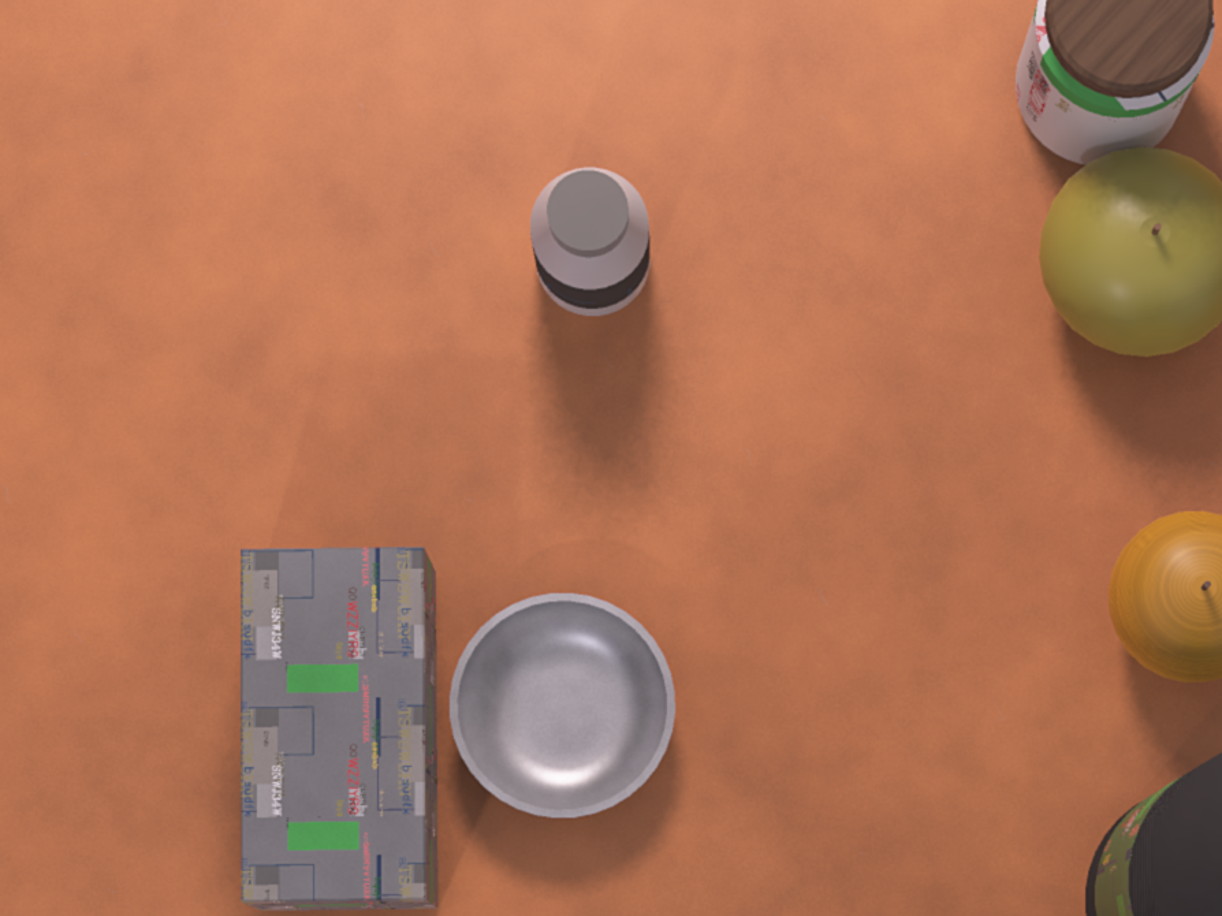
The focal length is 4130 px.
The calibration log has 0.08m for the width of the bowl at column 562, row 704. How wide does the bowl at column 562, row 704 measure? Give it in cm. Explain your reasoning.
Physical size ~ 8.0 cm (as stated)
Answer: 8.0 cm
